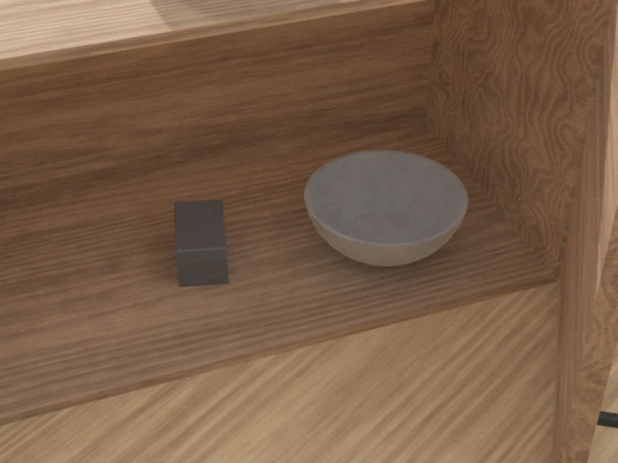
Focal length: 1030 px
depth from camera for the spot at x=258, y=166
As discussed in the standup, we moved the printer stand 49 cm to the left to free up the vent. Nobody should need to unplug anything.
81 cm
